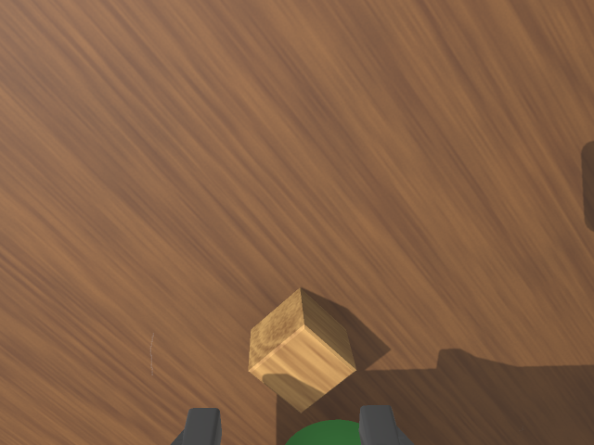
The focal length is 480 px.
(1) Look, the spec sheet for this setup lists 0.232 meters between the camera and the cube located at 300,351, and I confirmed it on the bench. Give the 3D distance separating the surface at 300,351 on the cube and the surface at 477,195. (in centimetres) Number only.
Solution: 12.1
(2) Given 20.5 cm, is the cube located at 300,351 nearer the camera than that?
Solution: no
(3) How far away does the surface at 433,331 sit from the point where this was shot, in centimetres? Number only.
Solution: 27.8
